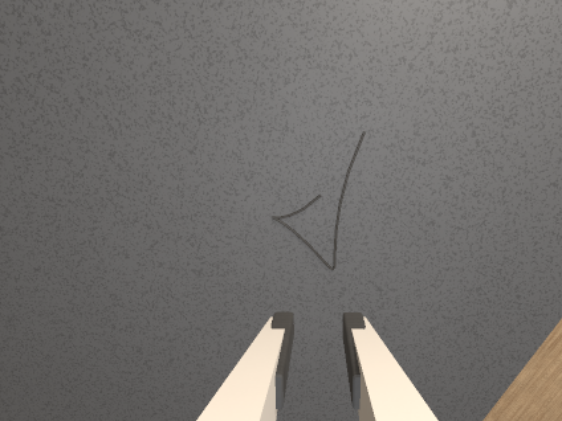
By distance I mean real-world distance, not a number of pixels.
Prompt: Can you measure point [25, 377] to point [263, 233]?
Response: It comes to 0.49 m.

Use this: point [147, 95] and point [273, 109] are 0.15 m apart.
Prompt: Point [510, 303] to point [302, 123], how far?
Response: I get 0.387 m.

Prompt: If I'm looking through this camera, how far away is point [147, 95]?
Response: The depth is 0.388 m.

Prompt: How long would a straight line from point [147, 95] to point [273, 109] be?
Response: According to the information above, 0.15 m.

